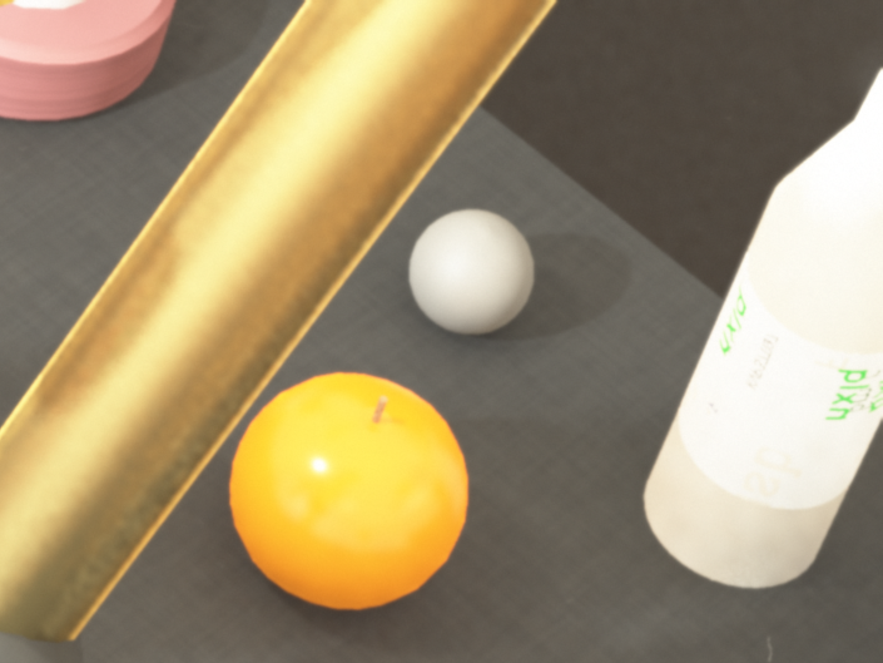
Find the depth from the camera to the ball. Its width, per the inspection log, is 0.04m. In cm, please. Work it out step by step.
Real size ≈ 4.0 cm (as stated)
Edges: (428, 315), (514, 228)
Apparent size = √((514 − 428)² + (315 − 228)²) = 122 px
Focal length ≈ 6000 px
Depth = focal length × real size / apparent size = 6000 × 4.0 / 122 = 196.7 cm
